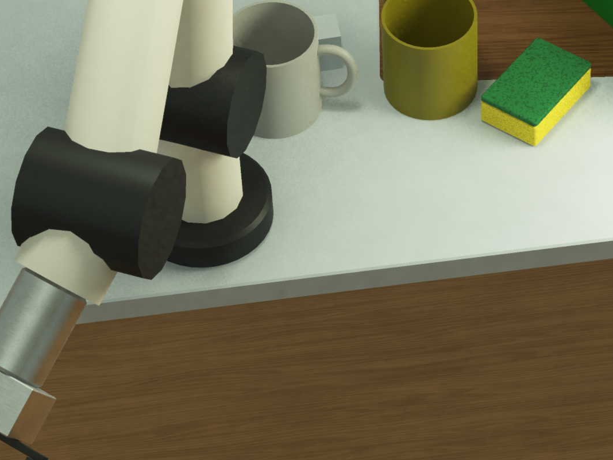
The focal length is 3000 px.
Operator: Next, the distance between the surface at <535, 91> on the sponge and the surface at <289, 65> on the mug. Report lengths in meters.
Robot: Around 0.24 m
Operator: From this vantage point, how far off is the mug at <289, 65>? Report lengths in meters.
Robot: Around 2.79 m
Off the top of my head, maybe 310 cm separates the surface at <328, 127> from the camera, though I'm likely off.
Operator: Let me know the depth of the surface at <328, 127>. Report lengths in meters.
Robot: Around 2.87 m
